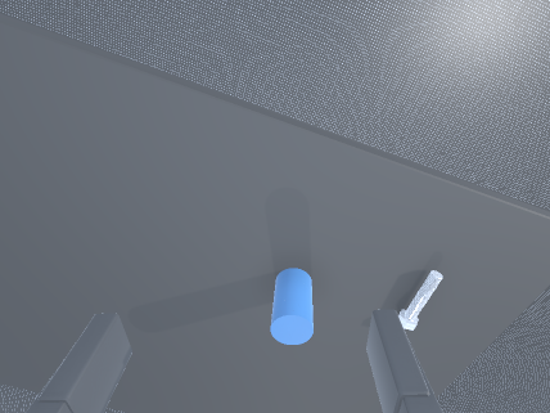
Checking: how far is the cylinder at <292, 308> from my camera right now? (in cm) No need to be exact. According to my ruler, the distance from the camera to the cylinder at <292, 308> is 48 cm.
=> 48 cm
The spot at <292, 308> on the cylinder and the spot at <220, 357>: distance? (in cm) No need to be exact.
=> roughly 31 cm
